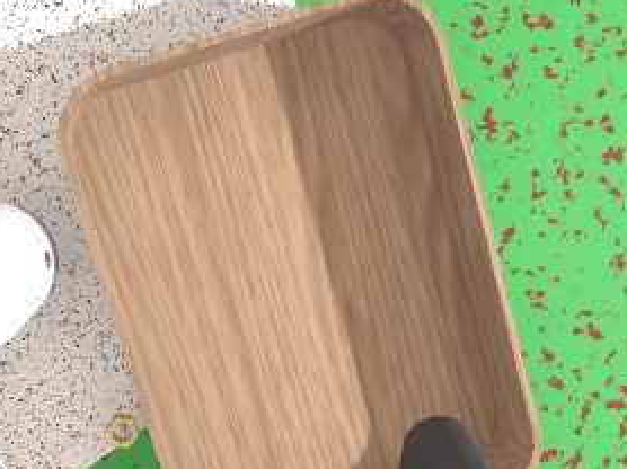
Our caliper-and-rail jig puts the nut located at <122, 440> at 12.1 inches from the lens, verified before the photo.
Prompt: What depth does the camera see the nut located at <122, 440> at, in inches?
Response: 12.1 inches

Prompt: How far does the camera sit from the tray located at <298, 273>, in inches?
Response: Approx. 12.9 inches

